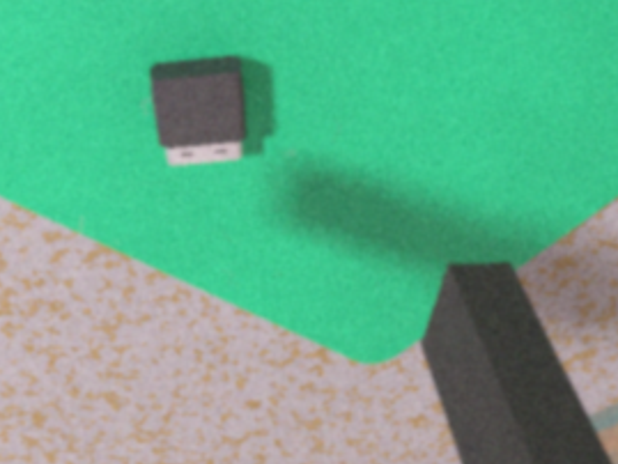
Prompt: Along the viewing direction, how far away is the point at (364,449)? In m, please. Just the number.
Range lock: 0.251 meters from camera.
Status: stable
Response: 0.251

